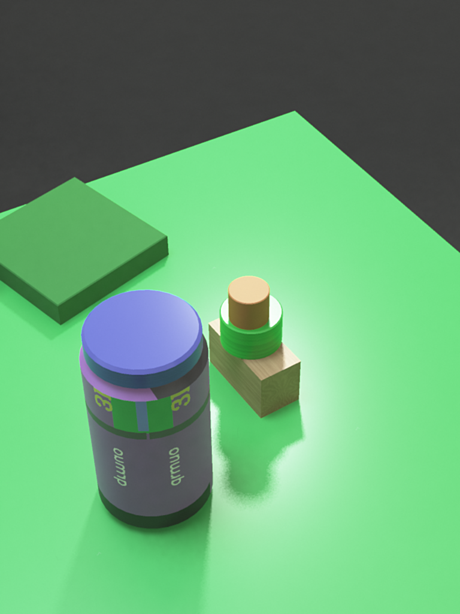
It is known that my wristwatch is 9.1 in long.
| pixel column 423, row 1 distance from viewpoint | 111.1 in |
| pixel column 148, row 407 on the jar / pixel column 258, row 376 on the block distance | 5.6 in |
